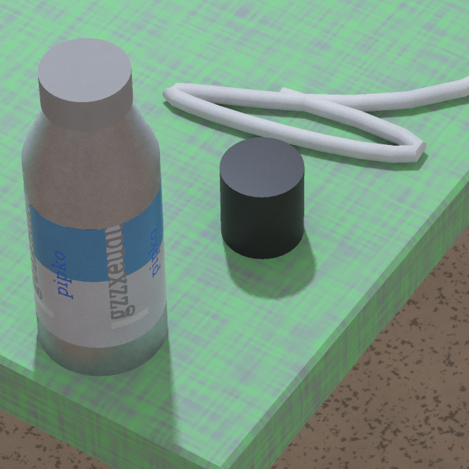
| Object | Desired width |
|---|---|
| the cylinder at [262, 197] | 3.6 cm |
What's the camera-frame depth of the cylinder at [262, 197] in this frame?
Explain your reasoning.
Physical span ≈ 3.0 cm
Edge pixels: (220, 198), (303, 198)
Apparent span = 303 - 220 = 83 px
Focal length ≈ 2760 px
Distance = focal length * physical span / apparent span = 2760 * 3.0 / 83 = 99.8 cm
